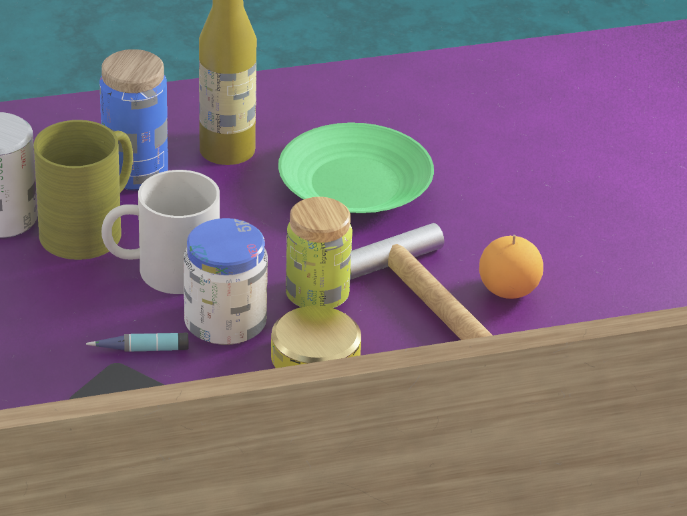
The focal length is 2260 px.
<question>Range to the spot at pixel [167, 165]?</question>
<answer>237 centimetres, roughly.</answer>
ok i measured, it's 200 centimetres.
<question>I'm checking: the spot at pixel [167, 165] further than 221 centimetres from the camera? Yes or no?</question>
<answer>No</answer>
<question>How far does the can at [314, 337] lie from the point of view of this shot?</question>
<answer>179 centimetres from the camera.</answer>
